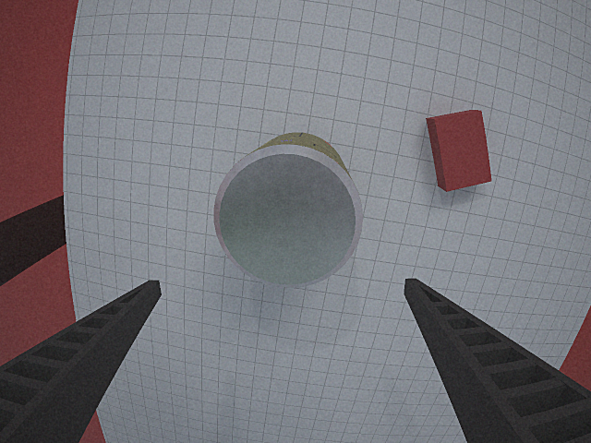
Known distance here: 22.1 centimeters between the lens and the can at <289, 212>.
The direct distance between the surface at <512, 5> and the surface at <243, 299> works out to 43.5 centimeters.
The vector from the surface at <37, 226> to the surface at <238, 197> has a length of 66.4 centimeters.
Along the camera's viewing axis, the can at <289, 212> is 22.1 centimeters out.
